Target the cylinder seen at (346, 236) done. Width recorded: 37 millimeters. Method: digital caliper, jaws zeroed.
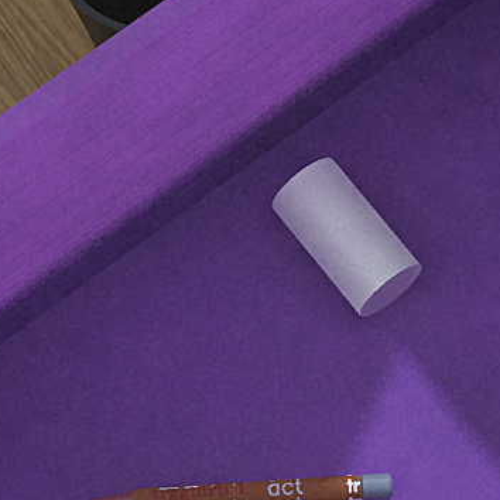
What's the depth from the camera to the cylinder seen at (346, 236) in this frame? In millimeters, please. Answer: Around 1289 millimeters
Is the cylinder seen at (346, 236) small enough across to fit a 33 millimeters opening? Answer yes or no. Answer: No
